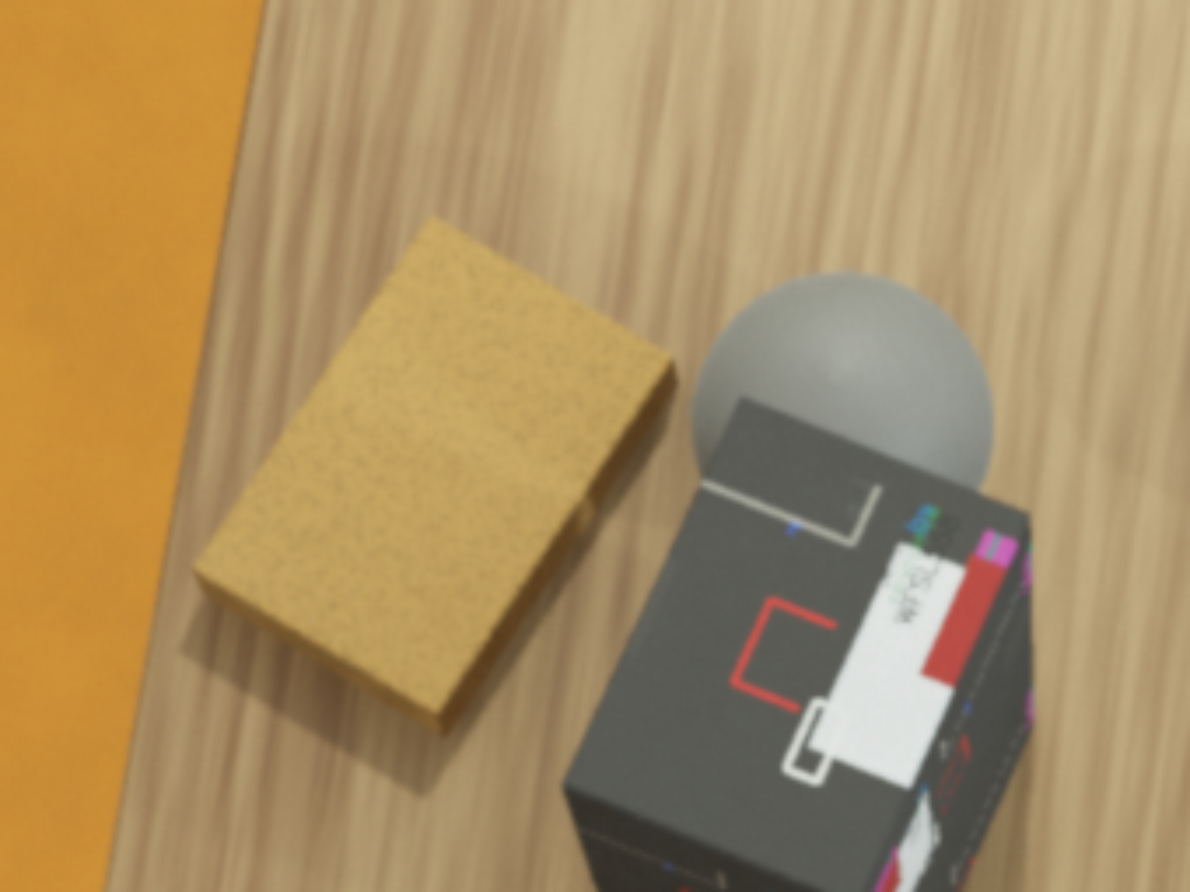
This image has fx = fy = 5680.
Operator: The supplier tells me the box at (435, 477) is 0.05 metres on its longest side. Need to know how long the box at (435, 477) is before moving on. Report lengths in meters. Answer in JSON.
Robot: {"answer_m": 0.05}
